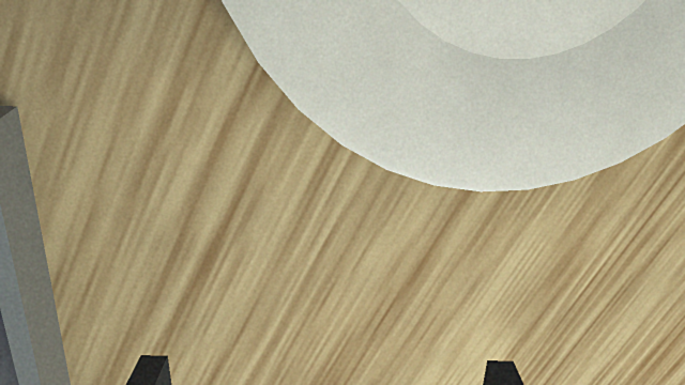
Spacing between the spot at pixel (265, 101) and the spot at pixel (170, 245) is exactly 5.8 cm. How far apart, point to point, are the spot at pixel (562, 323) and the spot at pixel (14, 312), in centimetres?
20.3
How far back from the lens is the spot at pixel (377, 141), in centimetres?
15.2
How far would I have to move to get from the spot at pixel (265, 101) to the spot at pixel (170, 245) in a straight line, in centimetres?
5.8
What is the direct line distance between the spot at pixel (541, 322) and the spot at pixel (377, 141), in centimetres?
12
